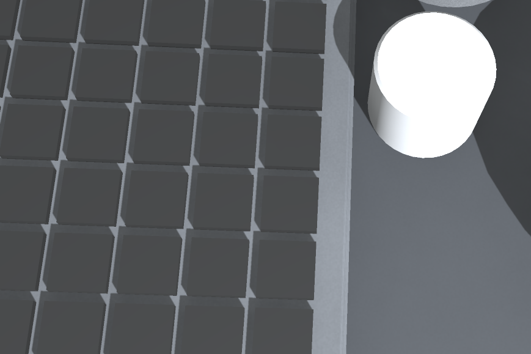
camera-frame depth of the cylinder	0.255 metres
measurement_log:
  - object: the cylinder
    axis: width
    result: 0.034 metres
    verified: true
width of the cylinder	0.034 metres
